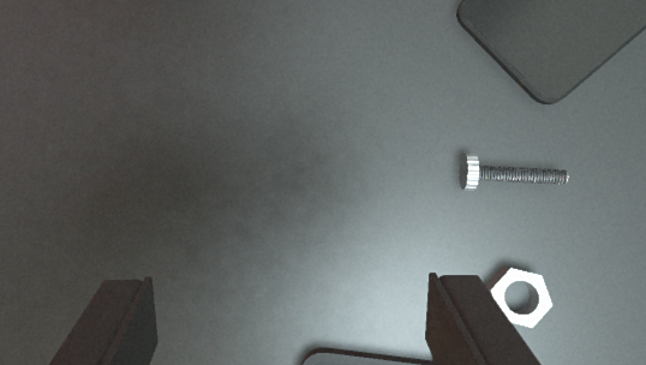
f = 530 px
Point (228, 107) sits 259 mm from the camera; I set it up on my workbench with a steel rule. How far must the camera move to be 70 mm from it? 189 mm
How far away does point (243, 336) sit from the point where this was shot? 250 mm
